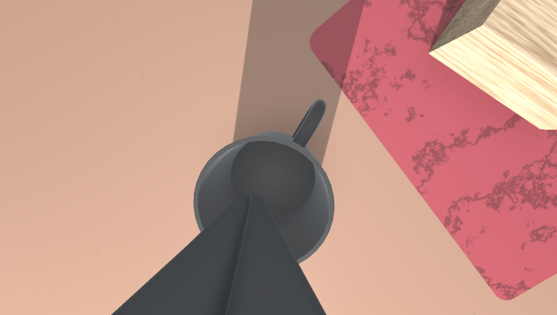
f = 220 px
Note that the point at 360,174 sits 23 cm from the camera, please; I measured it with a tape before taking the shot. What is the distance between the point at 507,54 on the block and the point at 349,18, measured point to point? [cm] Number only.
12.2
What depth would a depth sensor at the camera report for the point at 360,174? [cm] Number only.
23
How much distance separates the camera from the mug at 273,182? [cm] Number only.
23.1
